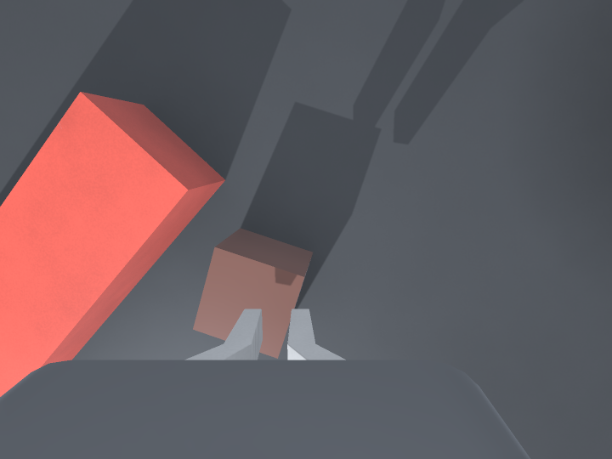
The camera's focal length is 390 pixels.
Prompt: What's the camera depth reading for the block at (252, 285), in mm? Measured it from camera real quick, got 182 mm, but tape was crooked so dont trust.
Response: approximately 155 mm

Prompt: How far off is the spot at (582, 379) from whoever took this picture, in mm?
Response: approximately 186 mm

